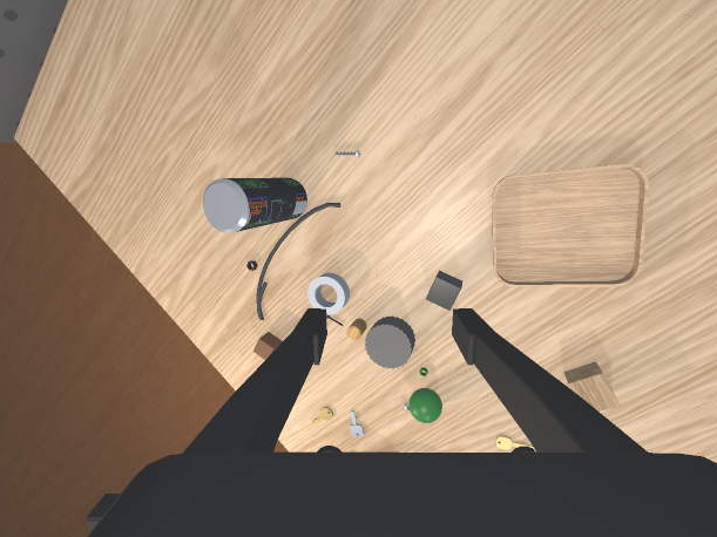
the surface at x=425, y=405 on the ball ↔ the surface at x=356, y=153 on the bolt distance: 318 millimeters.
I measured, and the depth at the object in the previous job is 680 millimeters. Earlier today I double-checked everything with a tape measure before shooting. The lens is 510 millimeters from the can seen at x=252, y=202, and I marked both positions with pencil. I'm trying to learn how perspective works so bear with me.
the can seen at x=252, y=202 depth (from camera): 510 millimeters.
